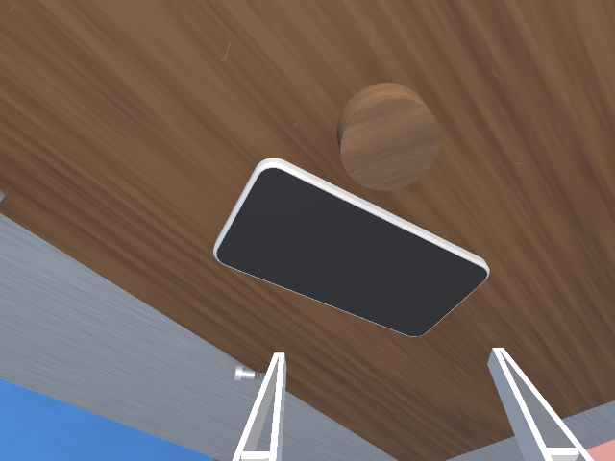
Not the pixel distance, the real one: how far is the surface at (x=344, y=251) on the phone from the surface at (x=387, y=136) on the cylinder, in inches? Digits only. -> 2.9
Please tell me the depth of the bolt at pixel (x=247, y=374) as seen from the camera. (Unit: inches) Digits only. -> 11.3
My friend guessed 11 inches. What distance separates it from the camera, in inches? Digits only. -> 11.3
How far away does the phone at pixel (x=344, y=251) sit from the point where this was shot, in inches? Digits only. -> 8.6
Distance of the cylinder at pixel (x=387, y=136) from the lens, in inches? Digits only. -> 6.6
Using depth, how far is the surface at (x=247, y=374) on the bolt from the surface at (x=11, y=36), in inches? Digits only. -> 9.1
